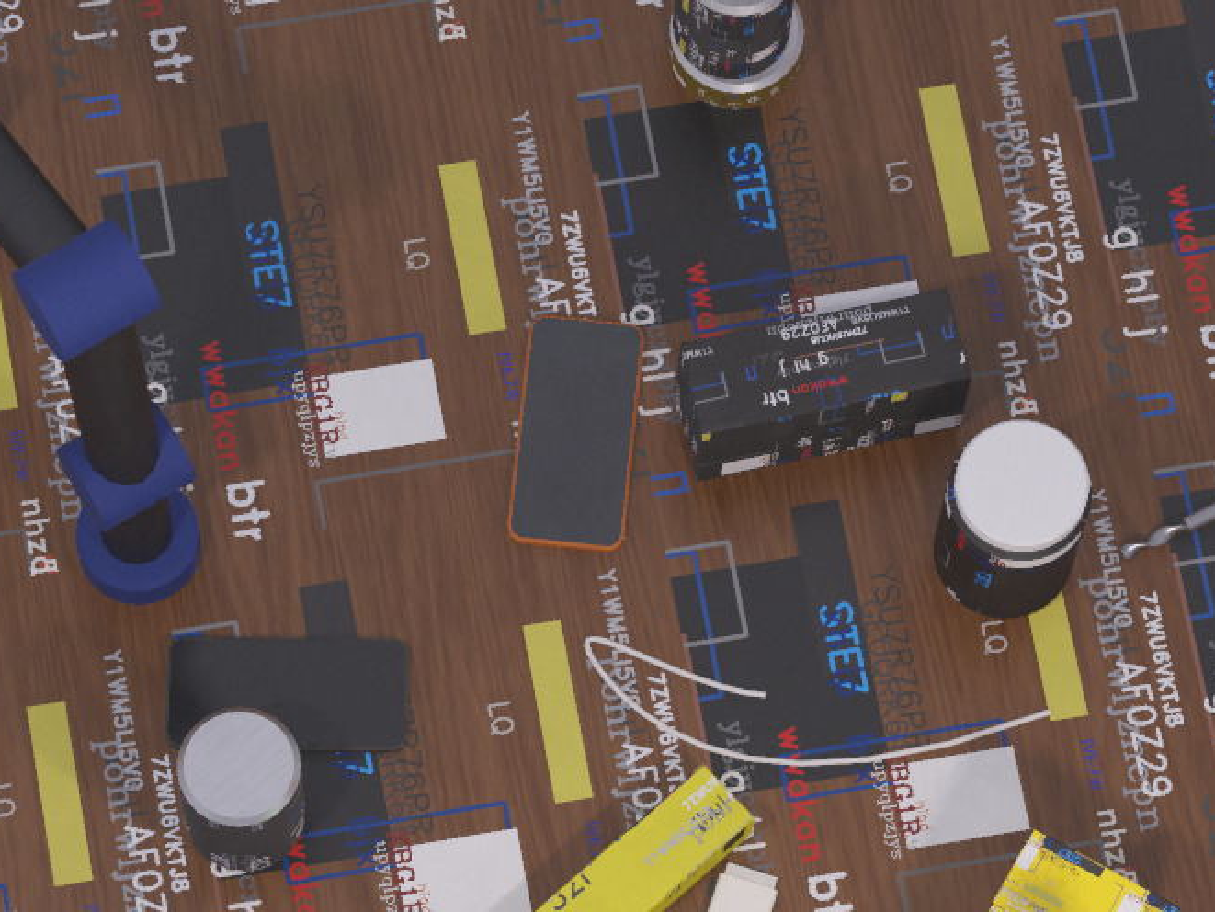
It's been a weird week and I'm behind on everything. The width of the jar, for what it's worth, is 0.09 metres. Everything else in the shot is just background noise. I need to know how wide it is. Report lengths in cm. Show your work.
Physical span ~ 9.0 cm (your figure)
No estimate is needed, so the answer is 9.0 cm.
